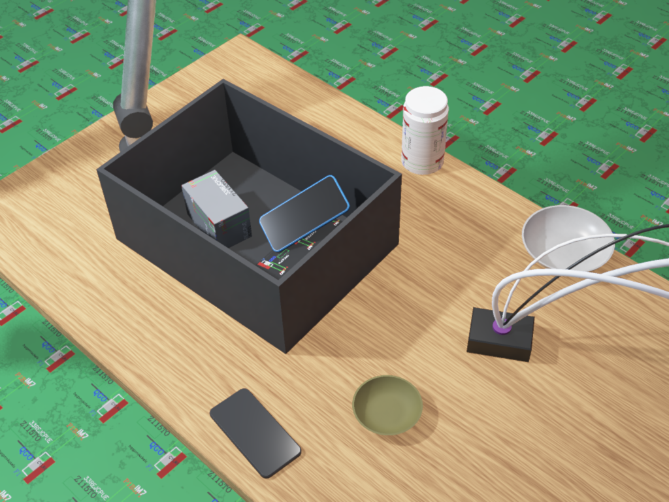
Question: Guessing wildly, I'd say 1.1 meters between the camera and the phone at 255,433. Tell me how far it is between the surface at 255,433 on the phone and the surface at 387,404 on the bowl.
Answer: Approximately 0.2 meters.

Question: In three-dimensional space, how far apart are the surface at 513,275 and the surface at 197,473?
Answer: About 1.09 meters.

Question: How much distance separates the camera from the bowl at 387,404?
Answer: Depth: 1.43 meters.

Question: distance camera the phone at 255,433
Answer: It's about 1.39 meters away.

